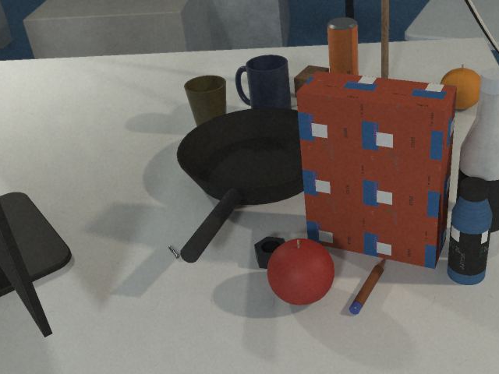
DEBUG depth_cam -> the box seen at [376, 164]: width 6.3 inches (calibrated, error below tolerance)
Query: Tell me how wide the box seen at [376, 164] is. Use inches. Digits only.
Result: 6.3
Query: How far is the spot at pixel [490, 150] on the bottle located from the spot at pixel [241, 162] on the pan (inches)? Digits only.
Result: 15.6
